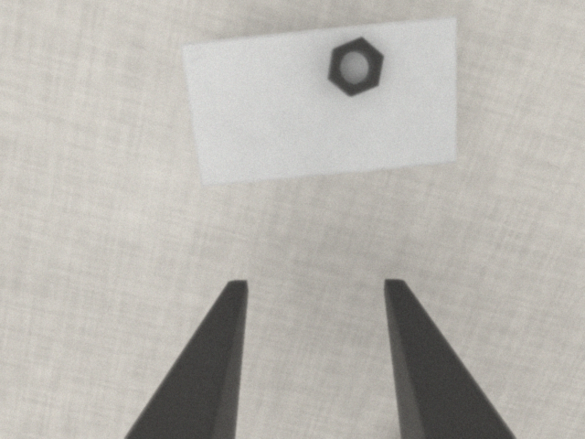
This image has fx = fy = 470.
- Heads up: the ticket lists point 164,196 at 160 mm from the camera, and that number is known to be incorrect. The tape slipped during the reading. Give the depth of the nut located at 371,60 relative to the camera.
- Roughly 118 mm from the viewpoint.
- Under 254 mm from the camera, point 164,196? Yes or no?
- yes
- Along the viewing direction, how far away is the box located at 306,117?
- It's about 128 mm away.
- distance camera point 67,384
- Its depth is about 196 mm.
